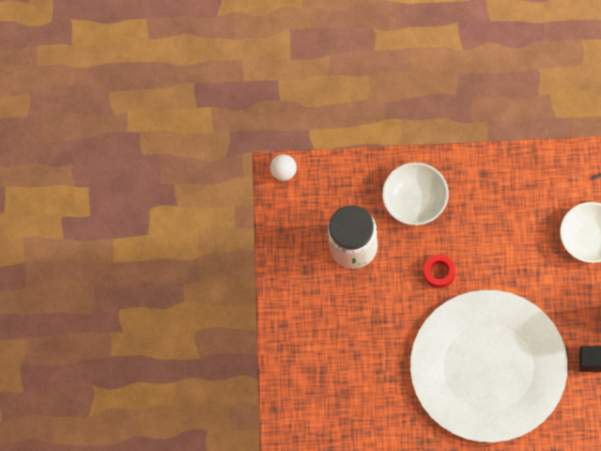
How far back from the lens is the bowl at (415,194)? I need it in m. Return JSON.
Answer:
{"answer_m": 3.66}
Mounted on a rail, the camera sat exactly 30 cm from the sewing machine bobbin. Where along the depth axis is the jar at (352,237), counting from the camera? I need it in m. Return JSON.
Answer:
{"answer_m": 3.53}
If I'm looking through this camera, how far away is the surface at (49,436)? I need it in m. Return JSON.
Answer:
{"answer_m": 4.47}
